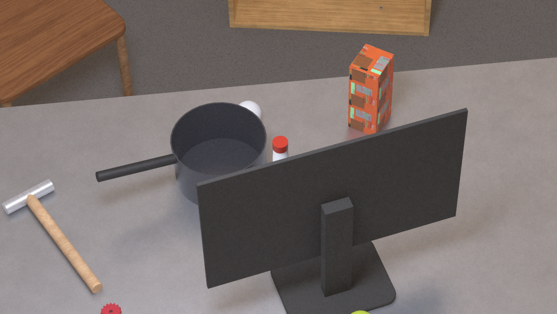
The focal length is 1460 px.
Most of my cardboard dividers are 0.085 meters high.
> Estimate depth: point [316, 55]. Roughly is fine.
~4.6 meters
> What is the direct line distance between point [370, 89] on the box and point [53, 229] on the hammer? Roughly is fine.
~0.7 meters
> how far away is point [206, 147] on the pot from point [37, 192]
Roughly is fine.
~0.4 meters
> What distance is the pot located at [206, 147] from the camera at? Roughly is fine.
~3.2 meters
